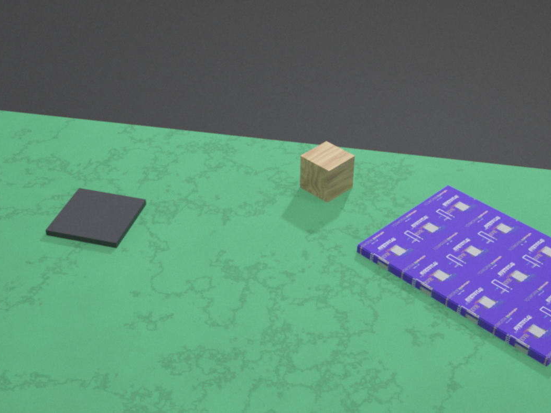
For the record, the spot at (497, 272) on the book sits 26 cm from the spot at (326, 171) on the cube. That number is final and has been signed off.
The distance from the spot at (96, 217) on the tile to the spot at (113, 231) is 4 cm.
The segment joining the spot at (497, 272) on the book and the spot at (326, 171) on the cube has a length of 26 cm.
